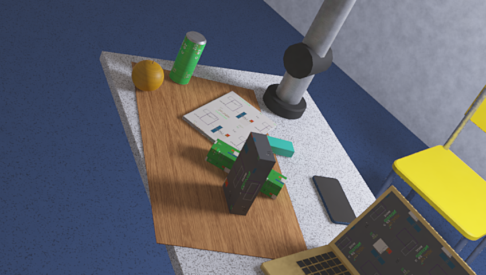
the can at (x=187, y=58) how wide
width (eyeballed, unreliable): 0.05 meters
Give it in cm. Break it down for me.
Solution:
Depth: about 184.4 cm
Edge pixels: (178, 54), (197, 62)
Size in the image = sqrt((197 - 178)^2 + (62 - 54)^2) = 21 px
Focal length: about 740 px
Real size = depth * size in the image / focal length = 184.4 * 21 / 740 = 5.2 cm
